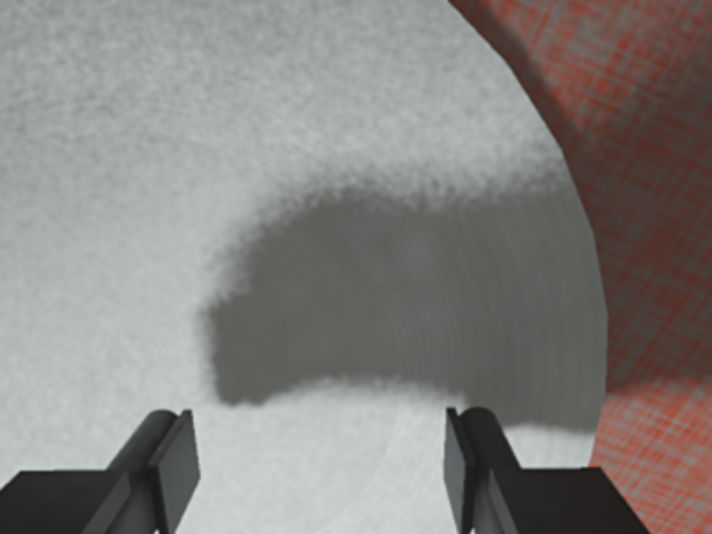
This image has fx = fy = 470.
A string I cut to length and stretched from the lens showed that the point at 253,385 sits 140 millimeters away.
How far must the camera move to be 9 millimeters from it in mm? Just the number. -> 131
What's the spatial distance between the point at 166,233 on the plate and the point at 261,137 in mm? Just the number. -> 38
